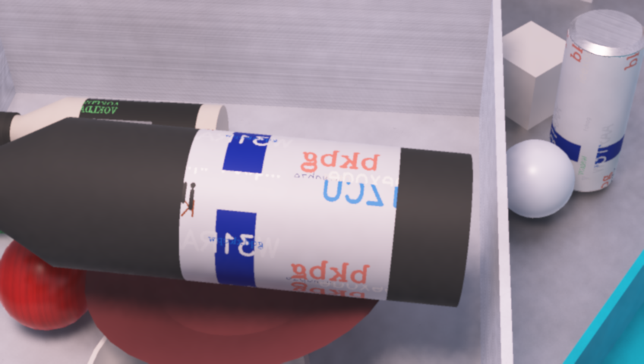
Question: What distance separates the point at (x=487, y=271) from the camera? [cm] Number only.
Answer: 66.2

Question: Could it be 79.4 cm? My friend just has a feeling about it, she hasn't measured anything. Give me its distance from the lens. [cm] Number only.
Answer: 66.2

